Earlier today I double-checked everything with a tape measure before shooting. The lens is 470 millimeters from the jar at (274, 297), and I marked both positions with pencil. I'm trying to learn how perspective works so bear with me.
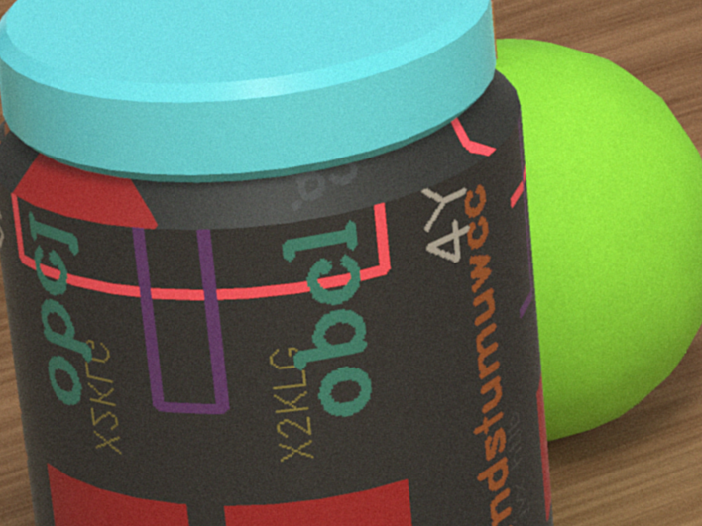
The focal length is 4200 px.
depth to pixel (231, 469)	479 millimeters
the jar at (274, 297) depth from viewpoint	470 millimeters
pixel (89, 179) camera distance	475 millimeters
